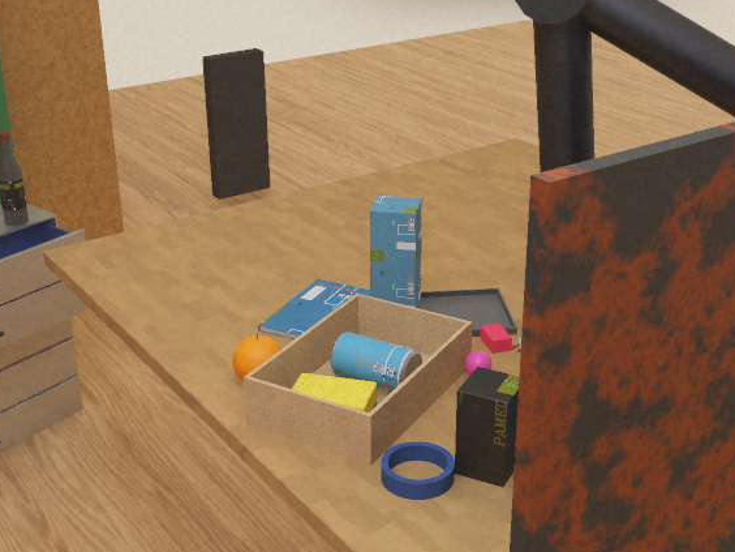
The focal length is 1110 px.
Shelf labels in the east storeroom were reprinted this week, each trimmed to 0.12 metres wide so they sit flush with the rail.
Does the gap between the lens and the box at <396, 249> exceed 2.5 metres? No.
